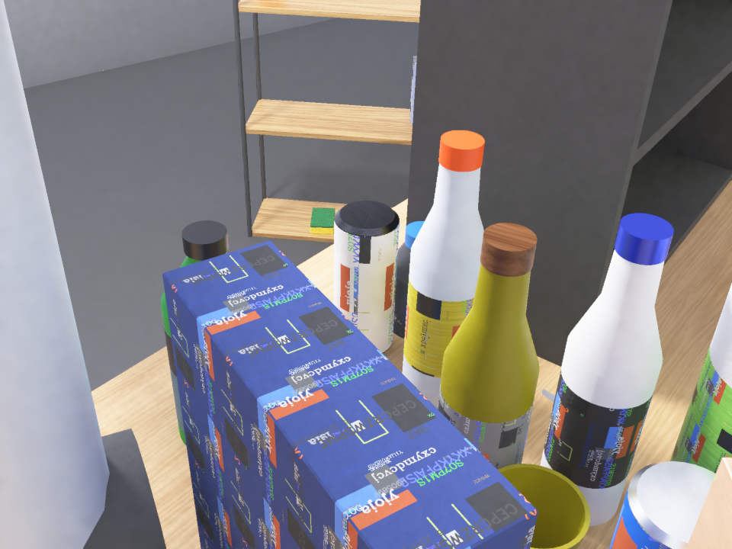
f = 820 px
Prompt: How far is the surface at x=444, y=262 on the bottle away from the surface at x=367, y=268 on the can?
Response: Close to 94 millimetres.

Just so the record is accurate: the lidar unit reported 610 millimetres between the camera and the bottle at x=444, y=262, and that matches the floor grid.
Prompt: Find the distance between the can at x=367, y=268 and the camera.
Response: The camera is 688 millimetres from the can at x=367, y=268.

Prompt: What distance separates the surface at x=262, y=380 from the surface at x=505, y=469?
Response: I get 265 millimetres.

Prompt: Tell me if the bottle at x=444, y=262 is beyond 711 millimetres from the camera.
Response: No

